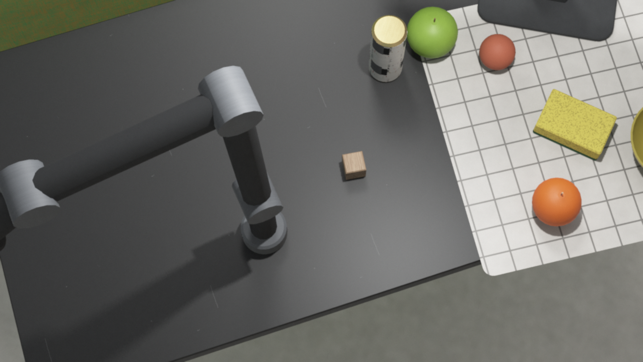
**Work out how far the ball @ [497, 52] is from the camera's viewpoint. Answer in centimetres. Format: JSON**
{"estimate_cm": 169}

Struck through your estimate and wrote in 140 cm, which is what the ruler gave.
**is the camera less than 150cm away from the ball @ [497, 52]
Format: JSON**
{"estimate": true}

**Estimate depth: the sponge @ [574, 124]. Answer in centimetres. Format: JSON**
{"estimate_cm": 139}

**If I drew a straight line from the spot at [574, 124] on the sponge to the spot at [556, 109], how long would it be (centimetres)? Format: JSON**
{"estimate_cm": 3}

